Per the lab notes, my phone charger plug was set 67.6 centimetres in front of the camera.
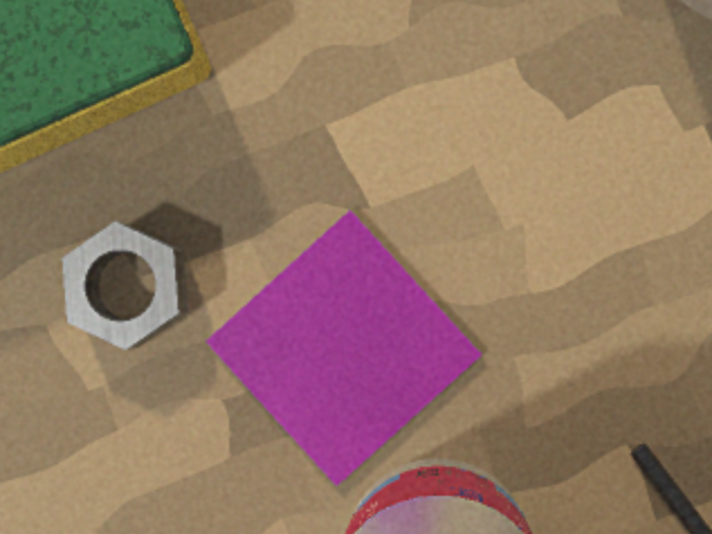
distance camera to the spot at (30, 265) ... 32.3 centimetres
